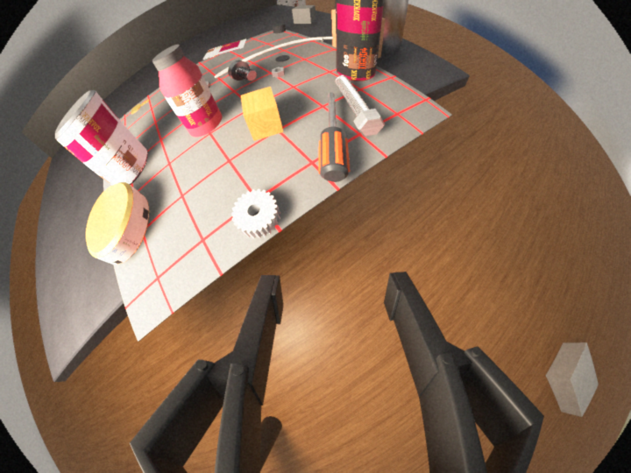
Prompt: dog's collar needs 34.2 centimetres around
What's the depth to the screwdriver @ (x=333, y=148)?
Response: It's 17.3 centimetres away.

